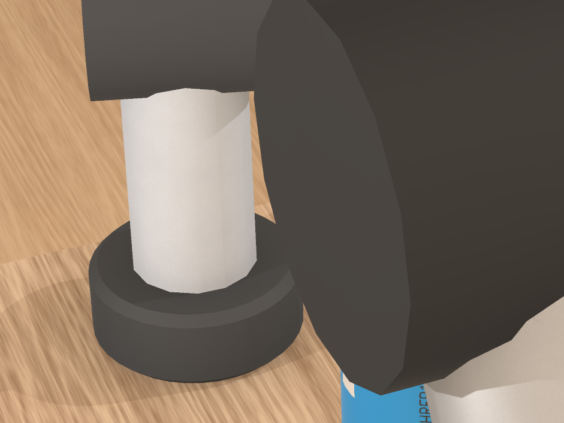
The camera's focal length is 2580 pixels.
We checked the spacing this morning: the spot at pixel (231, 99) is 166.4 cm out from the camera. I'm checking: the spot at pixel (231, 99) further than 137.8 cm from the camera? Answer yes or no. yes
